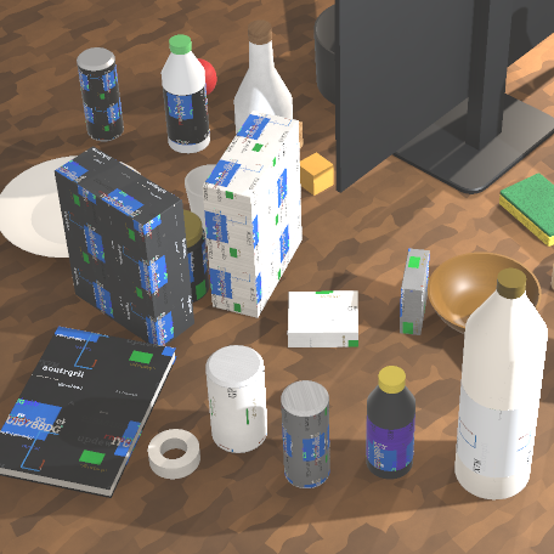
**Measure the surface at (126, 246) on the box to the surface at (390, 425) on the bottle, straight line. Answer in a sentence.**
That's roughly 0.39 m.

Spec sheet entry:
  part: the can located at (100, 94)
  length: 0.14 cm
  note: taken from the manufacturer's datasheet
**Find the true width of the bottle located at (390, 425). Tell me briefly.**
Probably around 0.05 m.

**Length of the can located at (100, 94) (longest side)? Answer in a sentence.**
About 0.14 m, going by the photo. Is 0.14 cm a typo?

